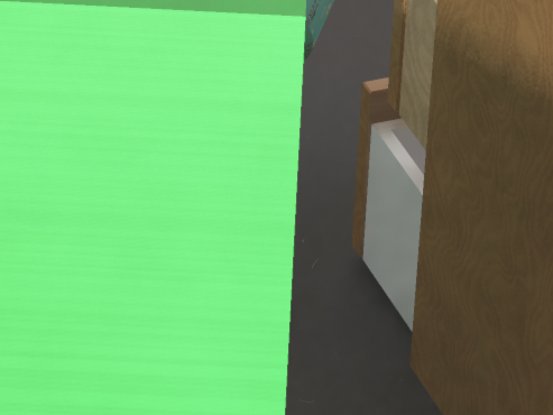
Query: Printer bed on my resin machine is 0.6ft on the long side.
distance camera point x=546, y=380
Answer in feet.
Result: 6.2
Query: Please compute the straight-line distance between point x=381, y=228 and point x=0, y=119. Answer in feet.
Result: 2.9
